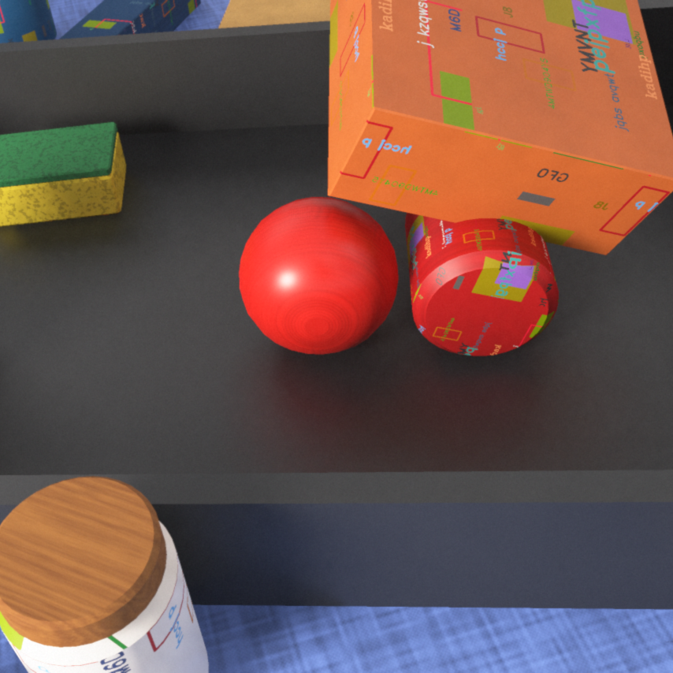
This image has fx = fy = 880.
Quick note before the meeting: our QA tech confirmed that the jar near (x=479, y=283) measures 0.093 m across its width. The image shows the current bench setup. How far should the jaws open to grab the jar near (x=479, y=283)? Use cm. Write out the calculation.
Actual span = 9.3 cm (as stated)
No estimate is needed, so the answer is 9.3 cm.
